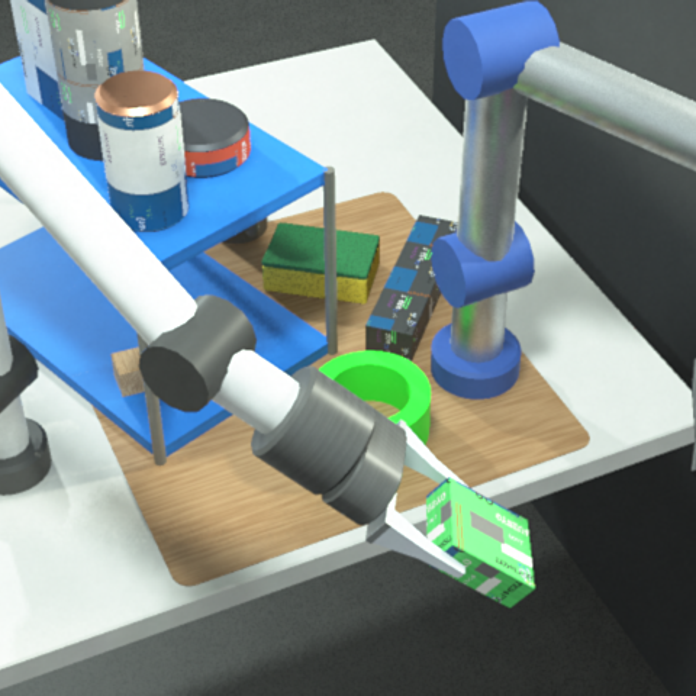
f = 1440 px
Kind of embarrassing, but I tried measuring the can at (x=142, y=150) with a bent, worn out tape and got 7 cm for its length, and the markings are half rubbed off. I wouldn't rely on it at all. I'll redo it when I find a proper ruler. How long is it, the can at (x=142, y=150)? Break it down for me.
Depth ≈ 118.9 cm
Endpoints: (133, 72), (153, 230)
Size in the image = √((153 - 133)² + (230 - 72)²) = 159 px
Physical size = depth × size in the image / focal length = 118.9 × 159 / 1440 = 13.1 cm
